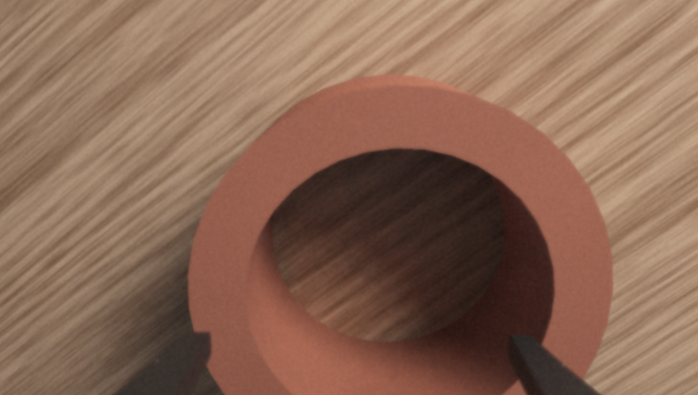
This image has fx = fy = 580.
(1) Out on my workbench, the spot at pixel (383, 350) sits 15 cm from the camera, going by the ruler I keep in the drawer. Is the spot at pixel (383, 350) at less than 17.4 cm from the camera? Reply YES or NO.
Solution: YES
